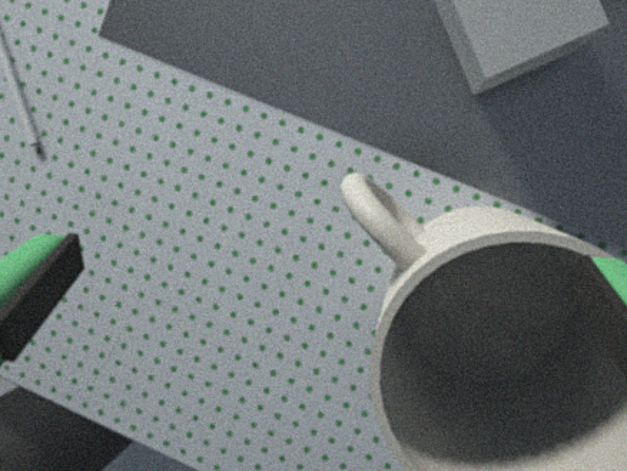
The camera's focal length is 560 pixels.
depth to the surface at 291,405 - 28.6 centimetres.
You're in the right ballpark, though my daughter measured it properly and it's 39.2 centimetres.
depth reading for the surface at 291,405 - 39.2 centimetres.
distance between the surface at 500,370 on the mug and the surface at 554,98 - 17.3 centimetres.
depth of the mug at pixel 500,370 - 35.7 centimetres.
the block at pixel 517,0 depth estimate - 27.6 centimetres.
